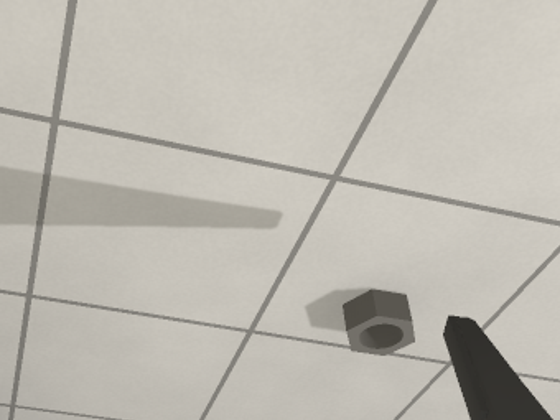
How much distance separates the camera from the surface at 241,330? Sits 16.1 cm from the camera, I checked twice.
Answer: 16.1 cm
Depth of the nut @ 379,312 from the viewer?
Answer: 14.9 cm
